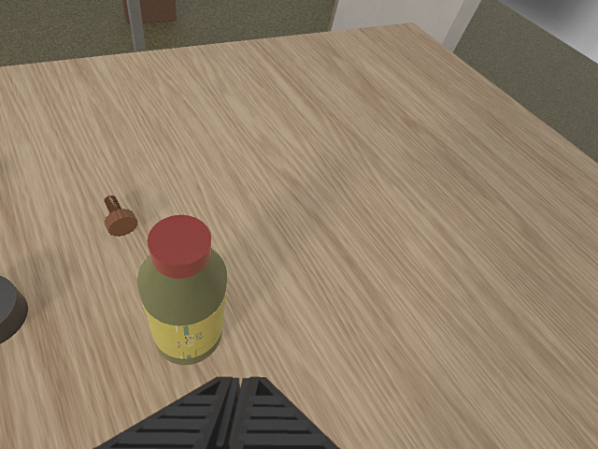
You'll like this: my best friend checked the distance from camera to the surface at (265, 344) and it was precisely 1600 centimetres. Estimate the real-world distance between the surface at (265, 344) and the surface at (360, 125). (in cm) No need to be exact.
The distance is about 31 centimetres.

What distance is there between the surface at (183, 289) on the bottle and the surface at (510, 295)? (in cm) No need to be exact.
Around 32 centimetres, point to point.

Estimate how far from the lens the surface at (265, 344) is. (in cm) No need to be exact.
I think there's been a mix-up: it looks like 28 centimetres, not 1600 centimetres.

